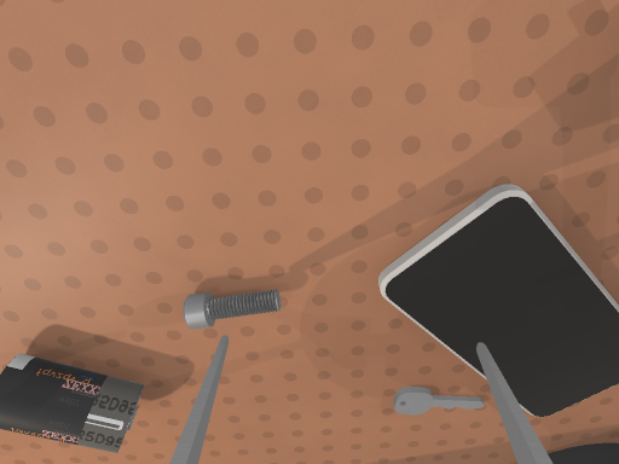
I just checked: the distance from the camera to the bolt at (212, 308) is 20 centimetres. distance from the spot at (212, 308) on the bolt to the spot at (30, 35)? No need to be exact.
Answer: approx. 14 centimetres
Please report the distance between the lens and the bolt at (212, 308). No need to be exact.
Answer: 20 centimetres
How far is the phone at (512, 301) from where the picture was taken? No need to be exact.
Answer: approx. 20 centimetres
